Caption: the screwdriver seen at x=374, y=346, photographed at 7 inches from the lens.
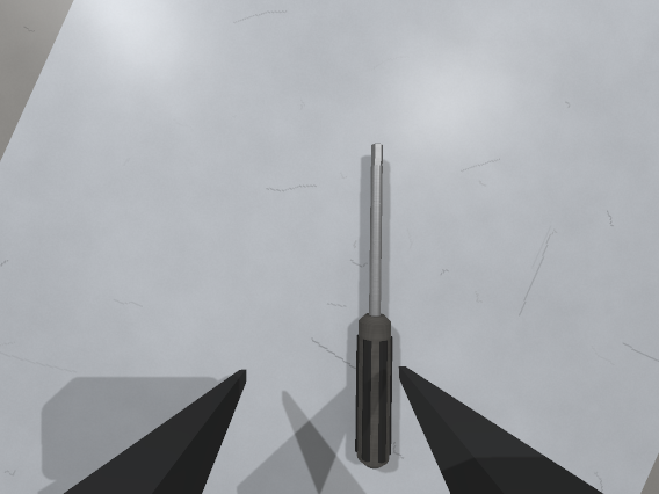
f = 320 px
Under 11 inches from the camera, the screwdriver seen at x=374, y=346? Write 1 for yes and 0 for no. 1
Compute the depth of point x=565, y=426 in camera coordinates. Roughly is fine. approximately 8 inches
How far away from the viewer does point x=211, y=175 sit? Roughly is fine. approximately 7 inches
